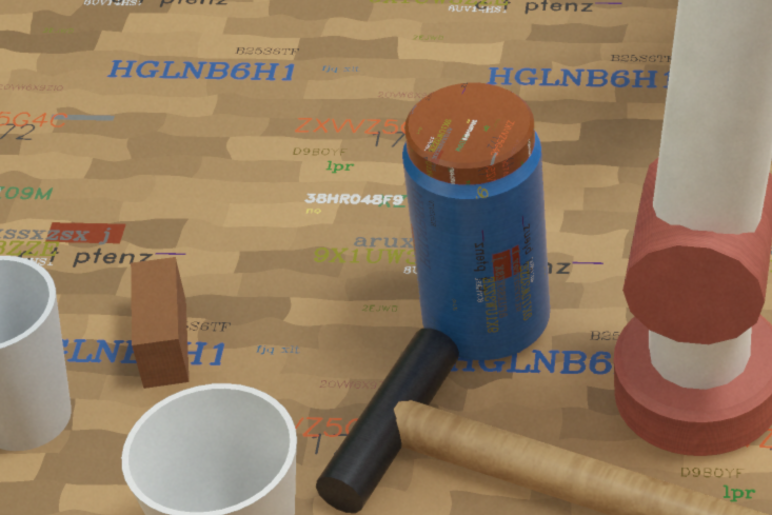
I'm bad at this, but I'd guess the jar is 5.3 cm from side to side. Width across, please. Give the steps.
Depth ≈ 103.2 cm
Edges: (411, 226), (544, 215)
Size in pixels = √((544 − 411)² + (226 − 215)²) = 133 px
Focal length ≈ 2000 px
Real size = depth × size in pixels / focal length = 103.2 × 133 / 2000 = 6.9 cm
